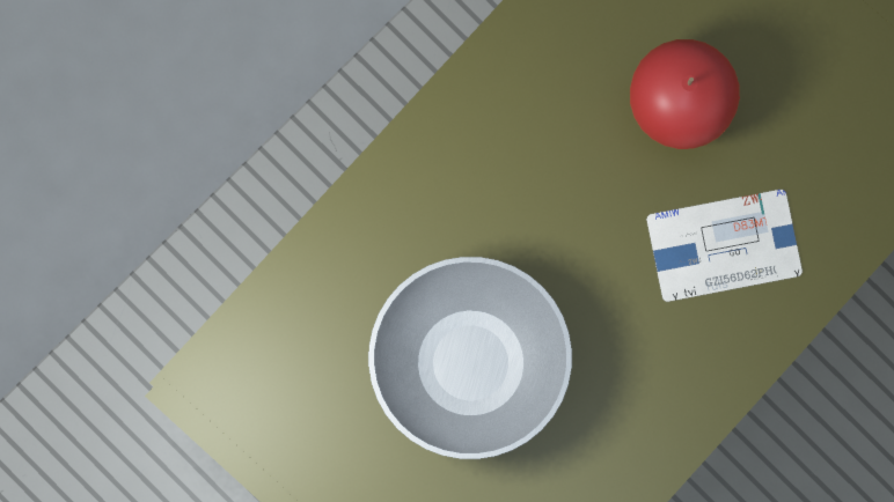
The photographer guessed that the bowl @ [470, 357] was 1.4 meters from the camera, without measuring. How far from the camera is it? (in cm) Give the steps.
Actual size ~ 11.7 cm
Endpoints: (369, 357), (570, 357)
Apparent size = 570 - 369 = 201 px
Focal length ~ 2000 px
Distance from the camera = focal length * actual size / apparent size = 2000 * 11.7 / 201 = 116.4 cm
